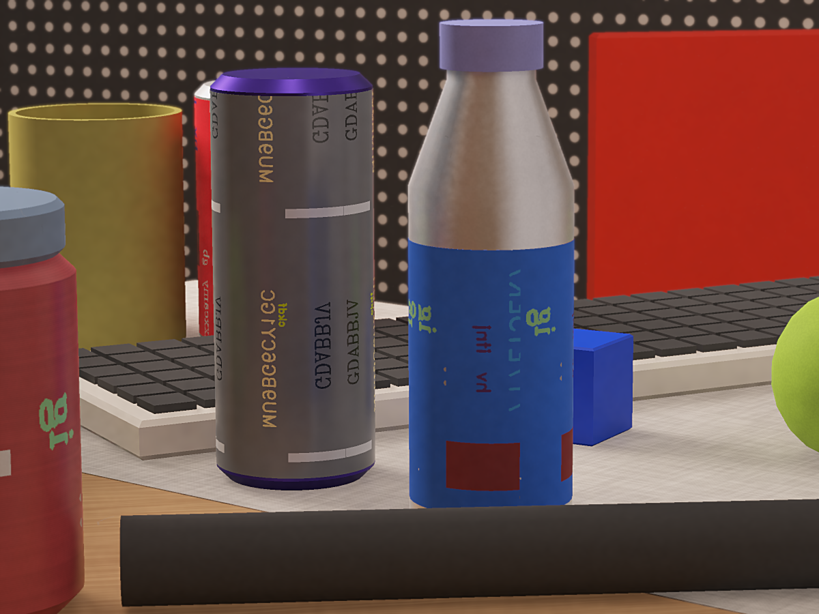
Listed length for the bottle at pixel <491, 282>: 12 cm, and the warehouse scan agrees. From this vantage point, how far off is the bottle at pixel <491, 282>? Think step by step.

True size ≈ 12.0 cm (as stated)
Edges: (491, 19), (491, 506)
Size in the image = 506 - 19 = 487 px
Focal length ≈ 2550 px
Distance = focal length · true size / size in the image = 2550 · 12.0 / 487 = 62.8 cm
